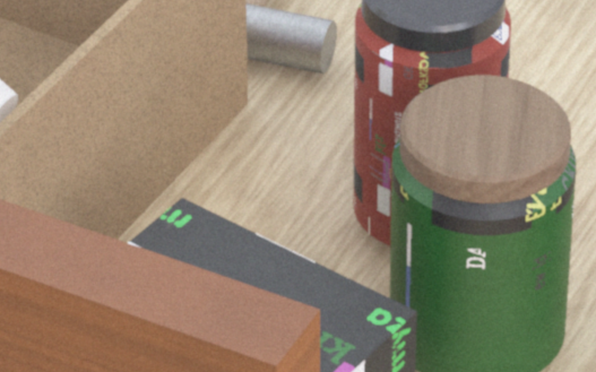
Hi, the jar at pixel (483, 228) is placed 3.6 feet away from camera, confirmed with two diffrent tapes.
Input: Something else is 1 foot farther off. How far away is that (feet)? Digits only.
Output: 4.6
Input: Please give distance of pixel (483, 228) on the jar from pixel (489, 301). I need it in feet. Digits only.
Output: 0.1
